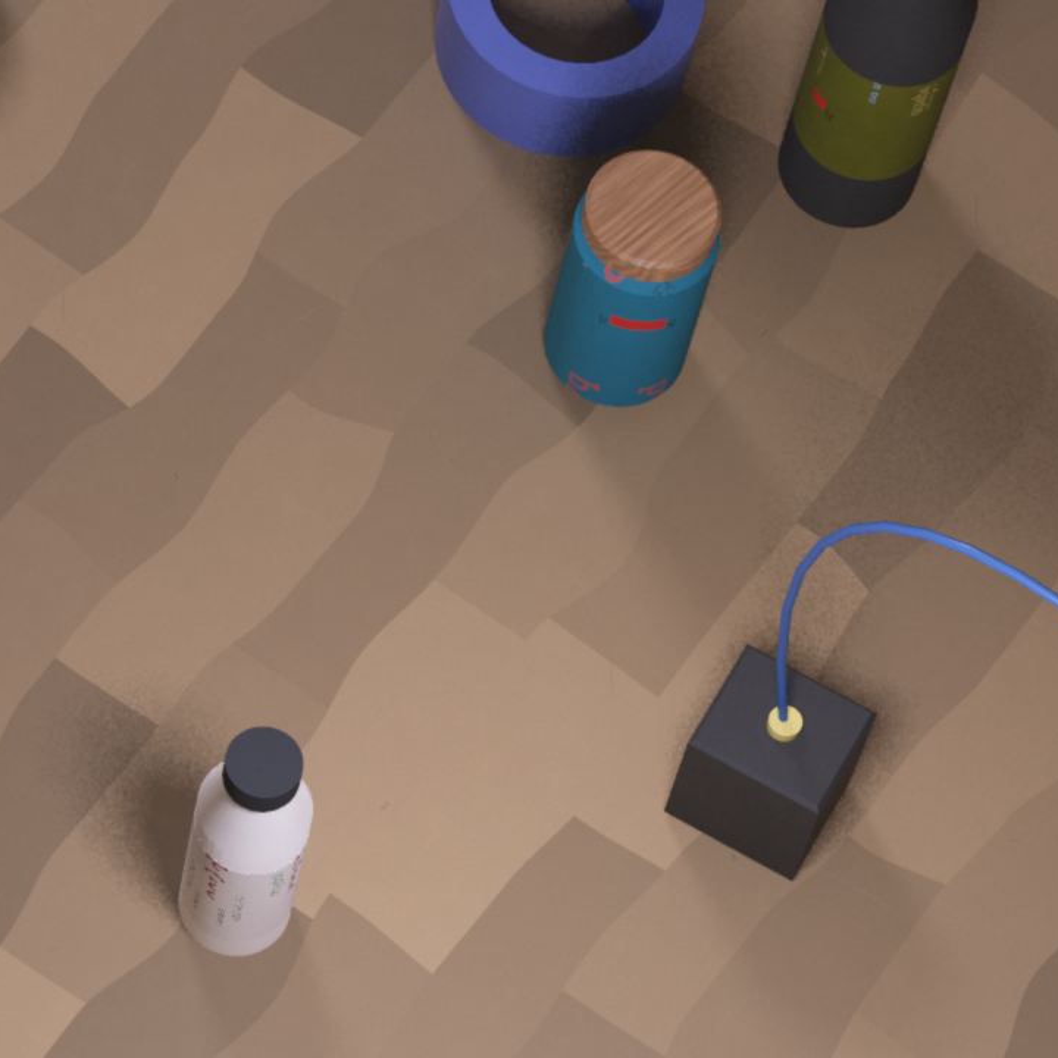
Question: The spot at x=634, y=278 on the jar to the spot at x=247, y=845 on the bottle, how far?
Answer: 1 foot

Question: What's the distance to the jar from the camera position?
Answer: 8.1 feet

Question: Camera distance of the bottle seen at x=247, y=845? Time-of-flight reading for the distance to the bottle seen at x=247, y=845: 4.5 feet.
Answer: 4.5 feet

